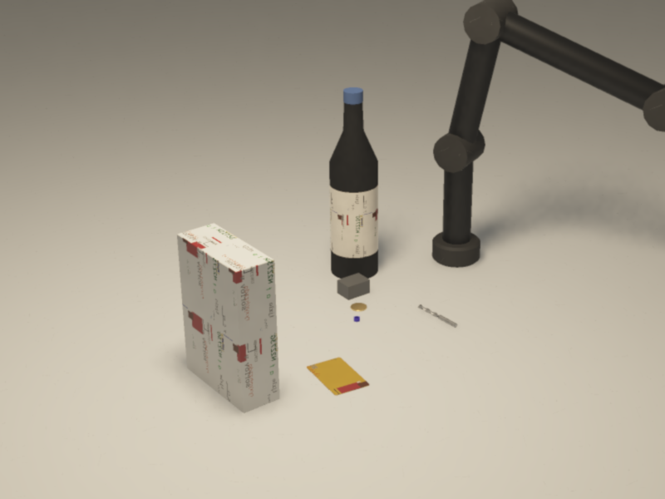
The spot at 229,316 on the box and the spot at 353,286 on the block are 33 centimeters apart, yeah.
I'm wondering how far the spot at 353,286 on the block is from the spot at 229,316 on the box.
33 centimeters
